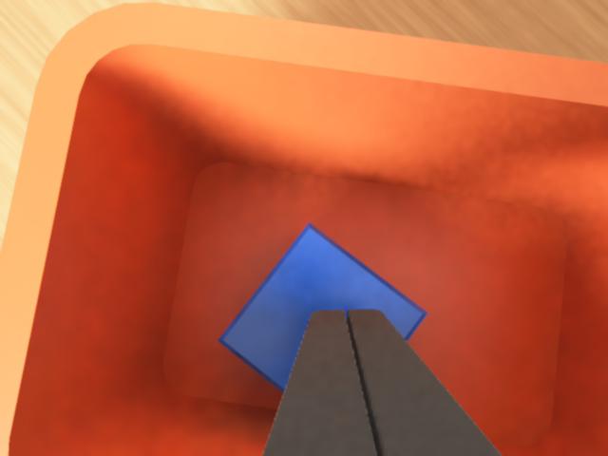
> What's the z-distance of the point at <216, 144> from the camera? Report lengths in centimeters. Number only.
14.6
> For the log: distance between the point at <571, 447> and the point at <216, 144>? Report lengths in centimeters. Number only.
13.7
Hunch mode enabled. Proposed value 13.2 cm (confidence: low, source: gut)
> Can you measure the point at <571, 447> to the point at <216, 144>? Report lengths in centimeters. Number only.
13.7
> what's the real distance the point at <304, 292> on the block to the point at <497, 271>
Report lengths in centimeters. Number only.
7.5
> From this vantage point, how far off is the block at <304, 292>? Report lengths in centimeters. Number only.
12.5
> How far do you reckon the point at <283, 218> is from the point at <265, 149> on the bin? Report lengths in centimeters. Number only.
3
